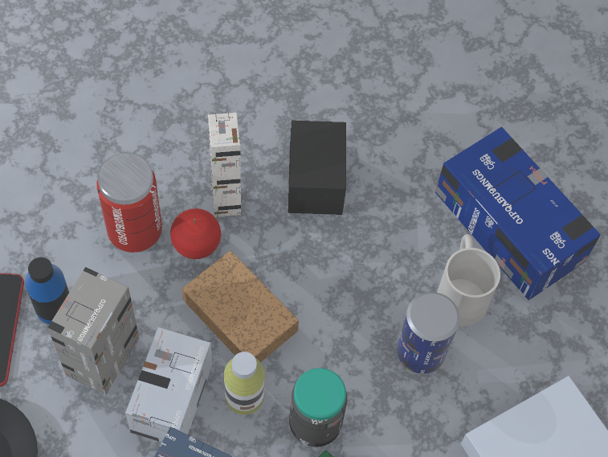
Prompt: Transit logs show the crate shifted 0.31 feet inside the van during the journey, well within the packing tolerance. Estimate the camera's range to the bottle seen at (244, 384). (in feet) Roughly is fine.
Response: 5

